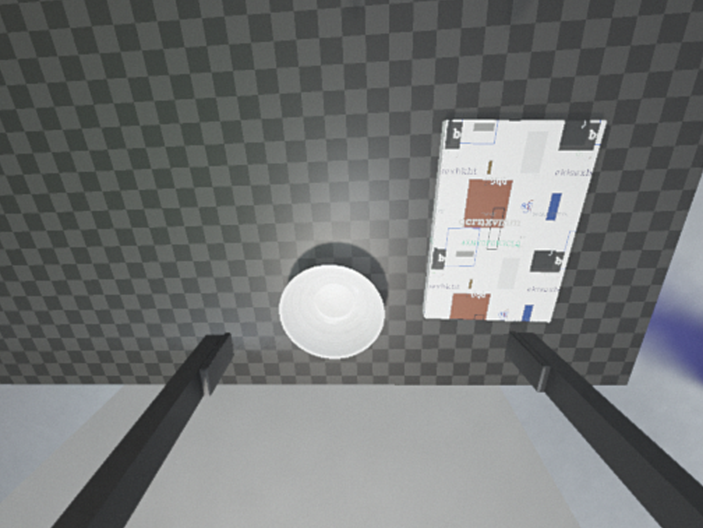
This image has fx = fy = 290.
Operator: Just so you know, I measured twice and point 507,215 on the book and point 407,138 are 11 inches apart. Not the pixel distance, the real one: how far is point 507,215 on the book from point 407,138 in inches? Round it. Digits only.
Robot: 11
